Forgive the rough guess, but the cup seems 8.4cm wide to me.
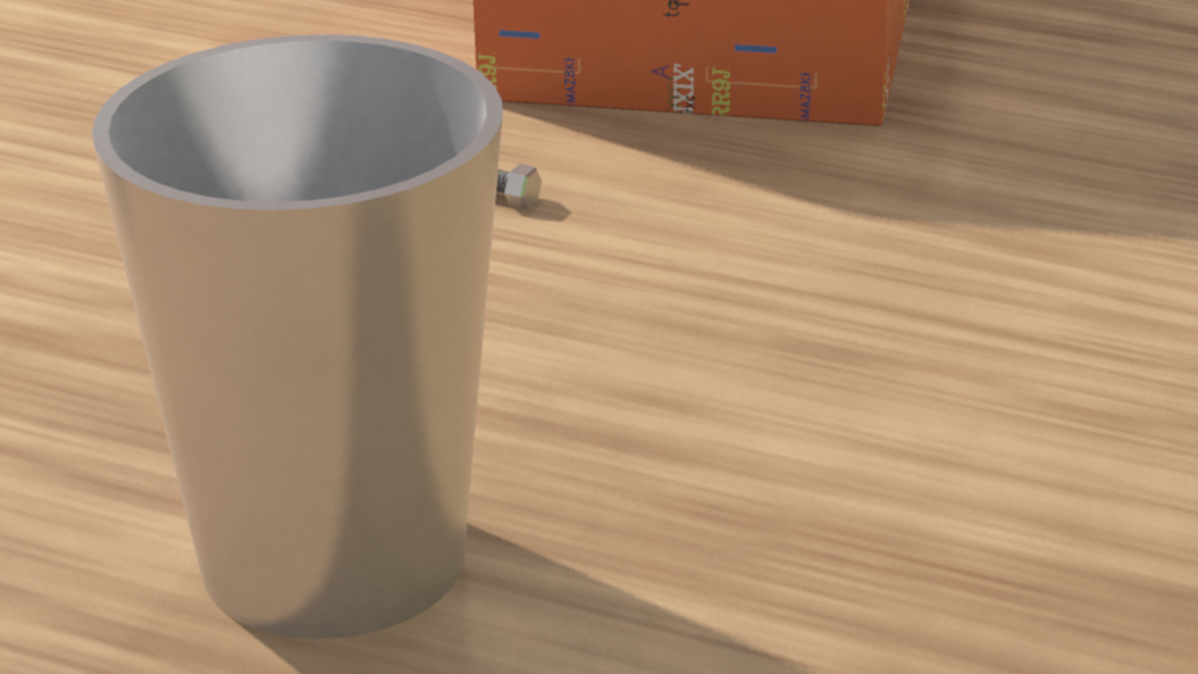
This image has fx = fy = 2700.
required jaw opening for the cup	6.4cm
